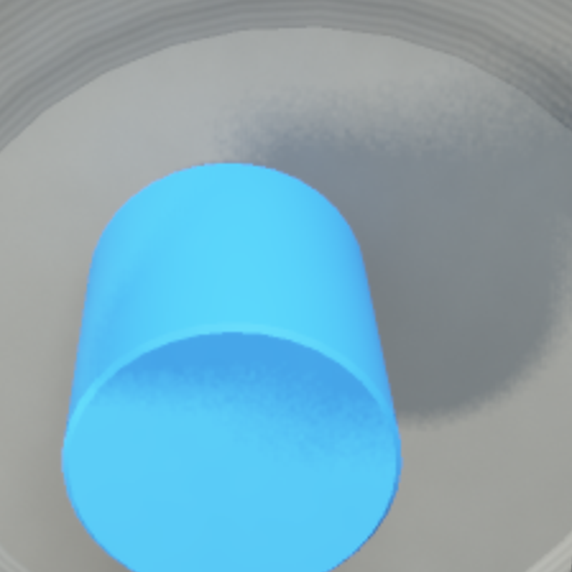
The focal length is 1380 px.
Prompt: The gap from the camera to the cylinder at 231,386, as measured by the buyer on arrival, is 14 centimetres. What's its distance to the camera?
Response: 14 centimetres.

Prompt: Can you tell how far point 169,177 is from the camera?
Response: Around 17.1 centimetres.

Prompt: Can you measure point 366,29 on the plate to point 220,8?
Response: Around 1.7 centimetres.

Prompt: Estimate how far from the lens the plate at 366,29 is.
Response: Around 16.5 centimetres.

